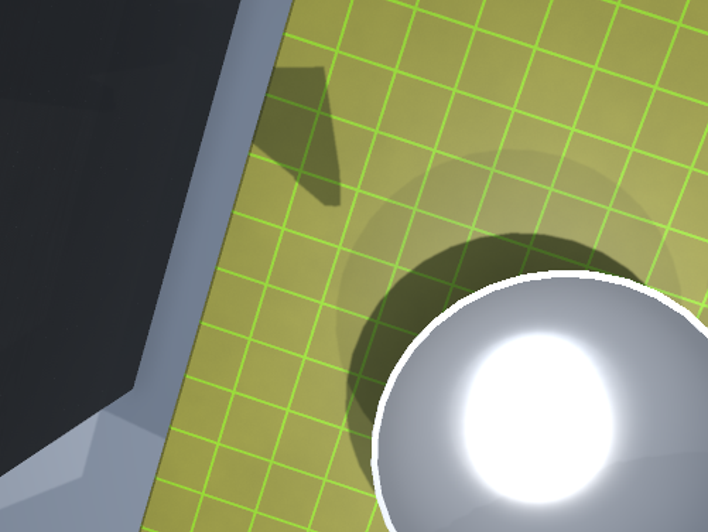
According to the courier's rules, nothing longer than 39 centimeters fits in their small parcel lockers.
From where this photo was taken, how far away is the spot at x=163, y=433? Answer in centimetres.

125.6 centimeters

